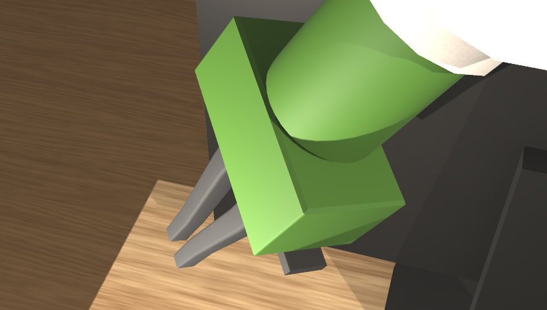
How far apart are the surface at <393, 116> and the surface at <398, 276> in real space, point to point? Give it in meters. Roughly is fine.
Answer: ~0.56 metres
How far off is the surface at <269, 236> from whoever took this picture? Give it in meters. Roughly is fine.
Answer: ~0.32 metres
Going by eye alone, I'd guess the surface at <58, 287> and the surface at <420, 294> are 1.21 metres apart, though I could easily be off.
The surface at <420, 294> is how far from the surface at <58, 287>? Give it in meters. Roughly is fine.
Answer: ~1.18 metres
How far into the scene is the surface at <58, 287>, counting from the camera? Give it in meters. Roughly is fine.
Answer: ~1.76 metres
